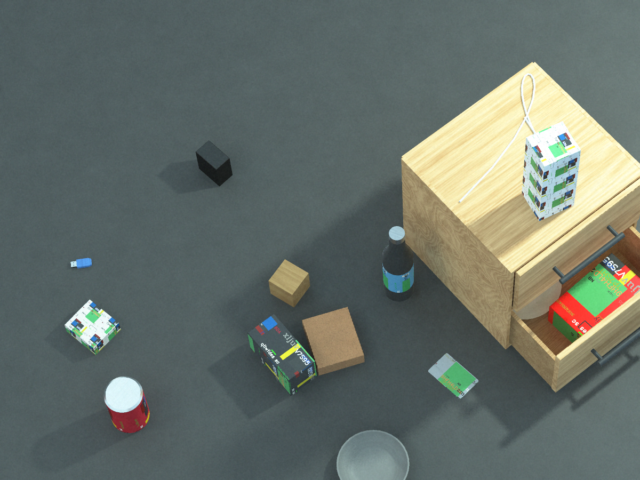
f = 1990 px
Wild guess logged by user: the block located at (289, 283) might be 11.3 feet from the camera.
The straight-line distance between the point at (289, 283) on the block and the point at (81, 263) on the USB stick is 1.4 feet.
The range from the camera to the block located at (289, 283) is 12.7 feet.
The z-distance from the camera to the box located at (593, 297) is 12.5 feet.
